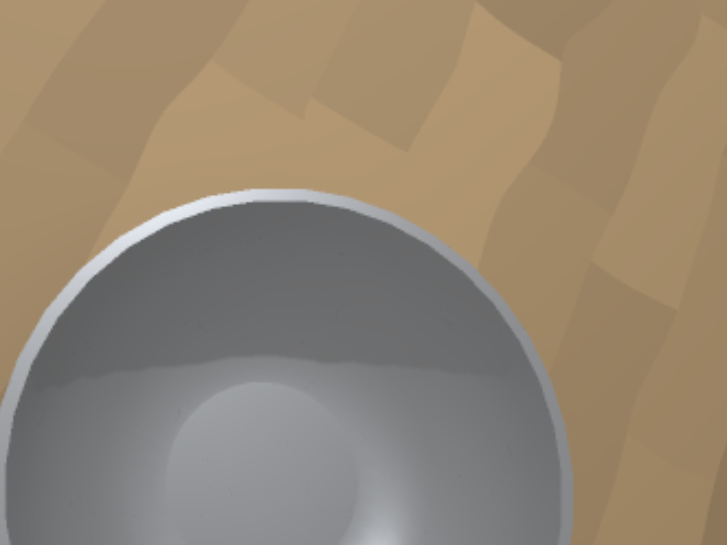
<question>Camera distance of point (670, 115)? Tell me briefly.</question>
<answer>Estimated at 30.8 centimetres.</answer>
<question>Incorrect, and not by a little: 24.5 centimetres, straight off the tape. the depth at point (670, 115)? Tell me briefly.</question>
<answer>Based on your figure, 24.5 centimetres.</answer>
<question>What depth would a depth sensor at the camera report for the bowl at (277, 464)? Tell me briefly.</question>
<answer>18 centimetres.</answer>
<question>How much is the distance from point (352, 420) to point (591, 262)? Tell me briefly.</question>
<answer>Straight line: 7.7 centimetres.</answer>
